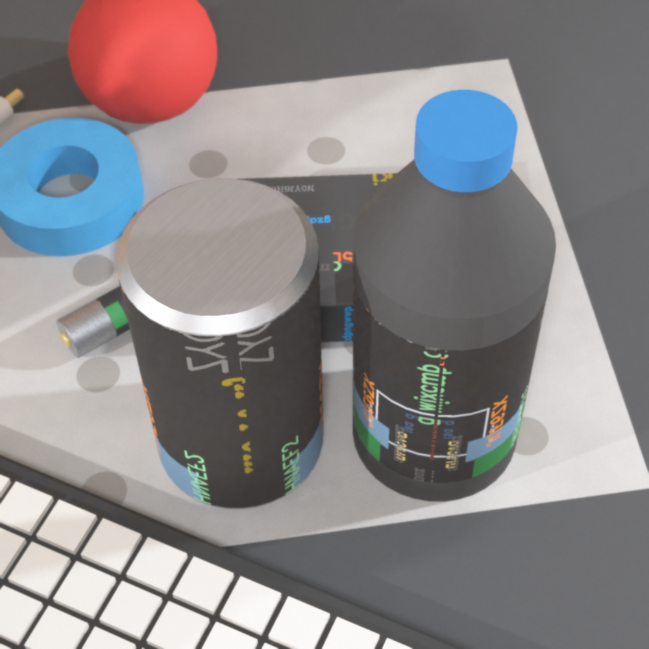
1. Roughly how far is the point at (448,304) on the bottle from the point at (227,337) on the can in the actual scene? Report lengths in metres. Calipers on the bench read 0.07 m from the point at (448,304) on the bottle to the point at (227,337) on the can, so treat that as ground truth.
Straight line: 0.07 meters.
